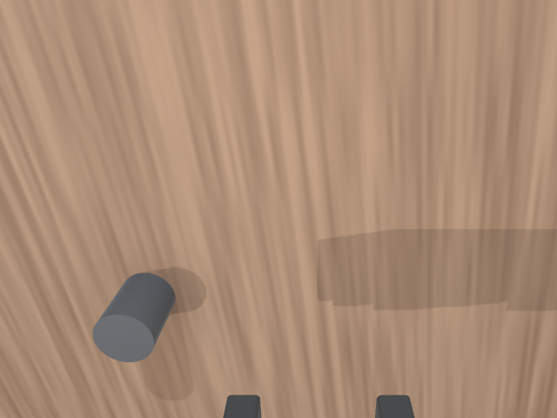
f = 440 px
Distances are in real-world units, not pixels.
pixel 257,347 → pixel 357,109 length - 11cm
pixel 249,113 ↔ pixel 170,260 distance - 7cm
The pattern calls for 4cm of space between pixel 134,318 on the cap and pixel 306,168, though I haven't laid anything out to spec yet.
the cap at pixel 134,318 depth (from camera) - 15cm
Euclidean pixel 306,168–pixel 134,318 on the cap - 8cm
